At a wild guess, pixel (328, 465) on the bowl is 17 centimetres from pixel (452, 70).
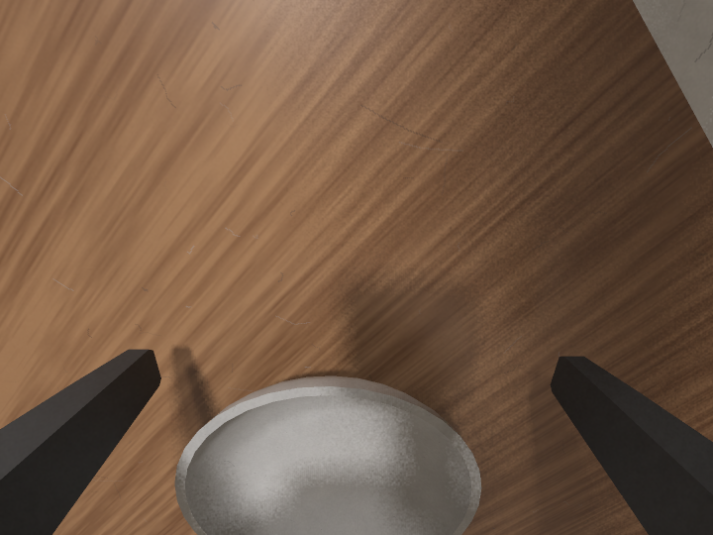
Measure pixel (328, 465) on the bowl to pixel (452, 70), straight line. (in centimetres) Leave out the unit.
13.1
